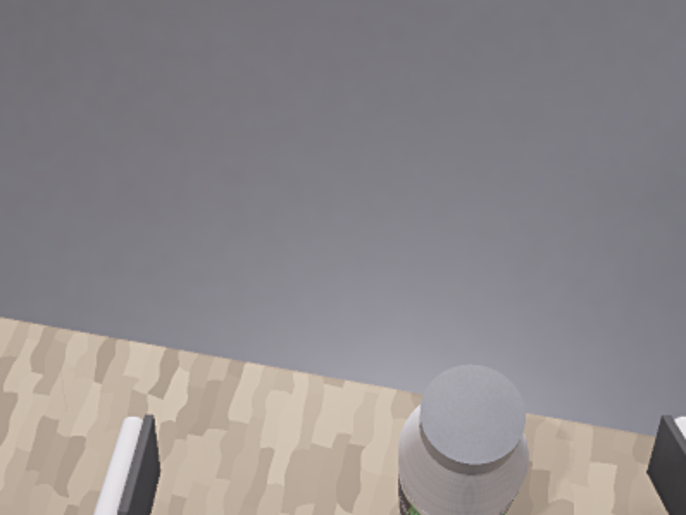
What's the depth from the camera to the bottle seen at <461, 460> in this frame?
23.2cm
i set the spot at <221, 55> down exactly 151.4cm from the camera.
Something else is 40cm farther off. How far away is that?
191.4cm
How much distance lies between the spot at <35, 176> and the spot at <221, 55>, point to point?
39.3cm
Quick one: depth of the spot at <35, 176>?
141.6cm
